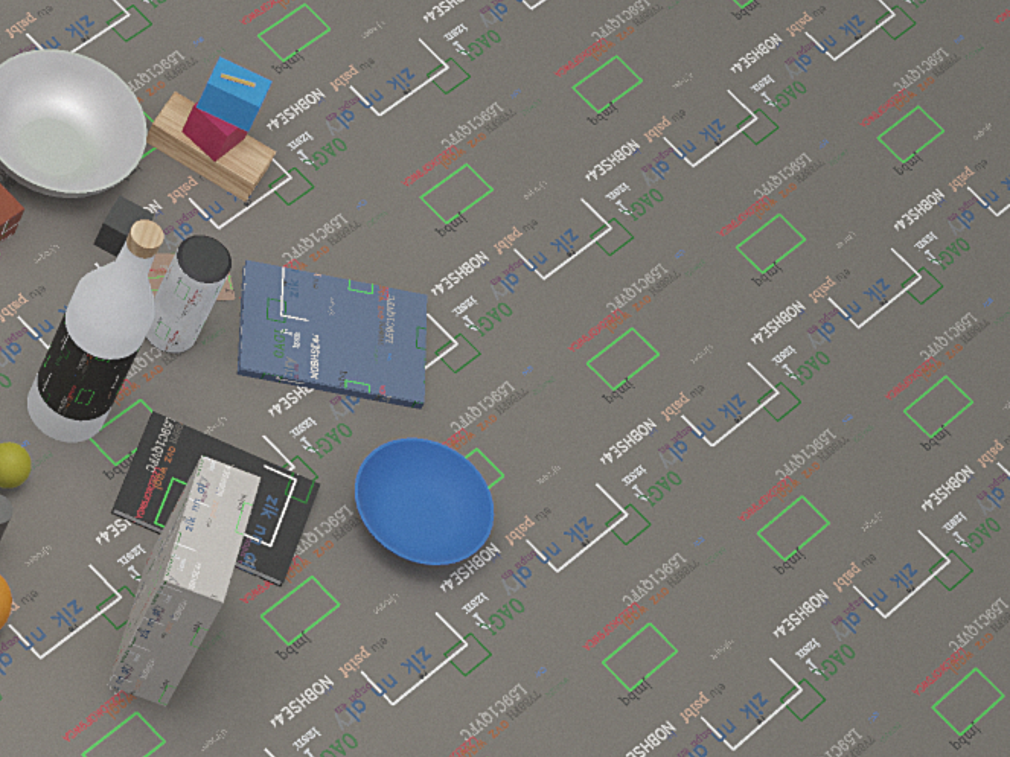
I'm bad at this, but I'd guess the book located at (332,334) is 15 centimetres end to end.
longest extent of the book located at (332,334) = 18 centimetres
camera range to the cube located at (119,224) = 441 centimetres
